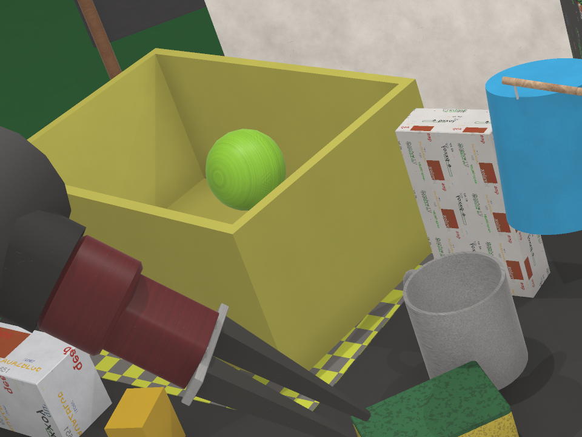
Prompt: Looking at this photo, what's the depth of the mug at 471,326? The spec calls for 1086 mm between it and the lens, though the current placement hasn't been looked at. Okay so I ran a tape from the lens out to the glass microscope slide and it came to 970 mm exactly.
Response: 1155 mm

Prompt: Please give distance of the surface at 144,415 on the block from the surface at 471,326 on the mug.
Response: 291 mm

